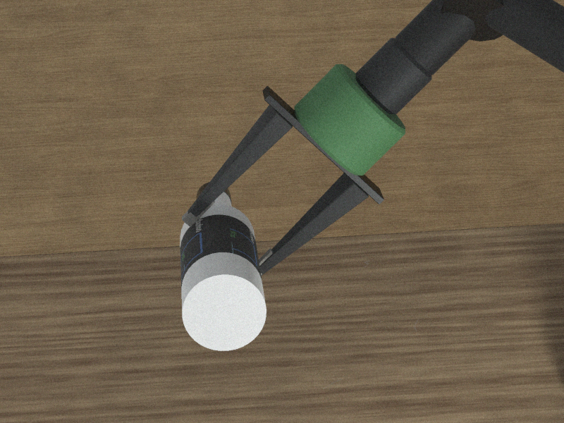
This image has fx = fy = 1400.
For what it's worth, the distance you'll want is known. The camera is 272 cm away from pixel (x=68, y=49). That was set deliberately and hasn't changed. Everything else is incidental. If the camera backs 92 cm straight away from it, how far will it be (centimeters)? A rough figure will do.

364 cm.

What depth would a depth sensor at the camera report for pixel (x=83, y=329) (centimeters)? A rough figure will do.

About 153 cm.

